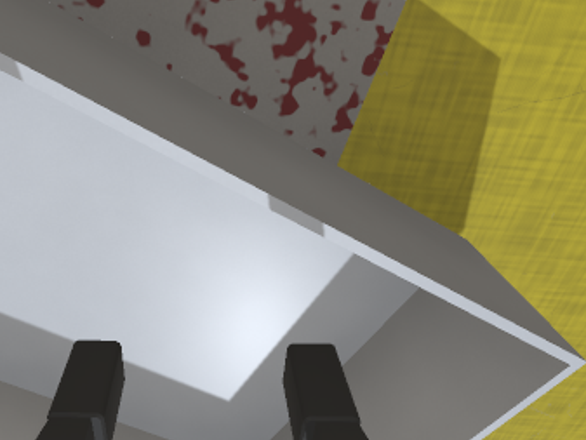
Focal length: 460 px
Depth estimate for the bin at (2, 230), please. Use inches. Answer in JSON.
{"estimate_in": 5.2}
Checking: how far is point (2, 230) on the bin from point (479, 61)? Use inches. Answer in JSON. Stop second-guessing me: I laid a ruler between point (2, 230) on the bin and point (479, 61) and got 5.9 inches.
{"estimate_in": 5.9}
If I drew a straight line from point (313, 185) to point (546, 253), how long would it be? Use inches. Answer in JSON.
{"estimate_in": 4.3}
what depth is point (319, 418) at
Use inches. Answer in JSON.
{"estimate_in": 3}
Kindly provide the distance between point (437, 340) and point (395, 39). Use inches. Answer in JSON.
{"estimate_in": 3.5}
